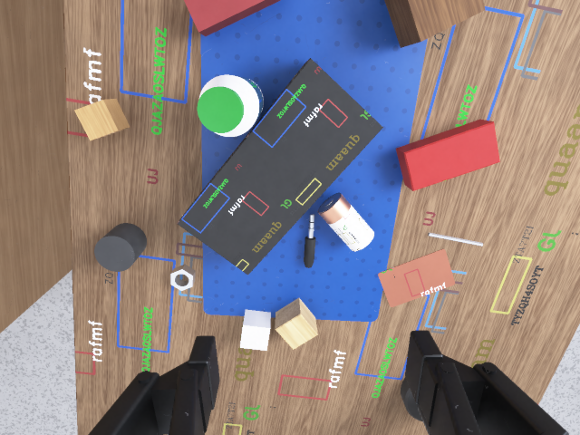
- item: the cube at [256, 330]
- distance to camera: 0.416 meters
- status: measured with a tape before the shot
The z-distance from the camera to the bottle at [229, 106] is 0.232 meters.
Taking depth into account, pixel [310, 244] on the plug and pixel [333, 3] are 0.235 meters apart.
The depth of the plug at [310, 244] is 0.403 meters.
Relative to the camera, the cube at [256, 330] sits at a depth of 0.416 meters.
